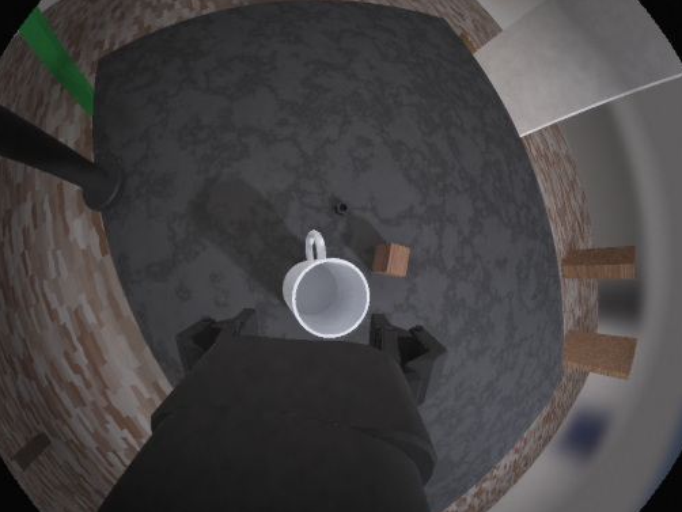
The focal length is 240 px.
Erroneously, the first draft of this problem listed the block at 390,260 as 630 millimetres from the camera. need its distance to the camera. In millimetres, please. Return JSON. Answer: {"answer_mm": 353}
